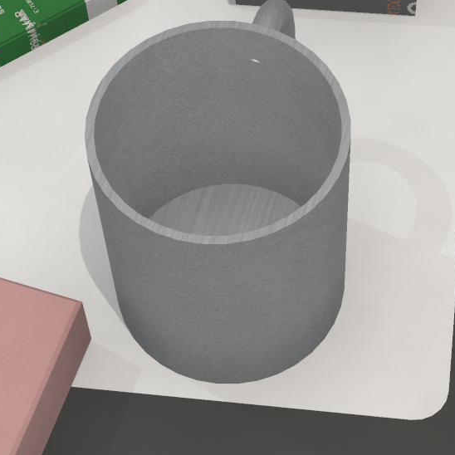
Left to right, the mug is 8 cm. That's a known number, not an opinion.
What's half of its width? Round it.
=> That comes to 4 cm.
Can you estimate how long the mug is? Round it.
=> It's 13 cm long.
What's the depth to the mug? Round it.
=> Depth: 62 cm.
